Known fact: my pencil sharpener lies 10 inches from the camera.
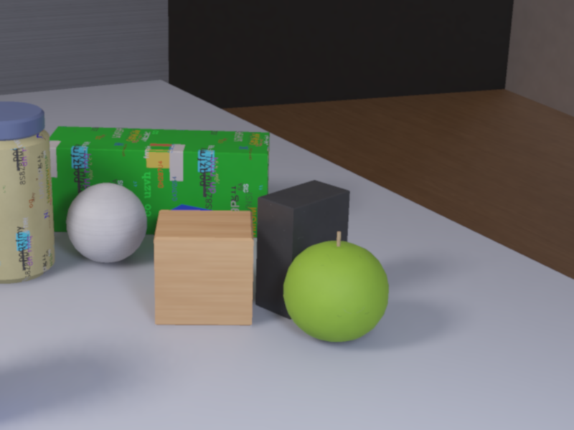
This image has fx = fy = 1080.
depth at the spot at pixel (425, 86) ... 171 inches.
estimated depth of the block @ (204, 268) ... 30 inches.
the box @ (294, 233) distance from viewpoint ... 30 inches.
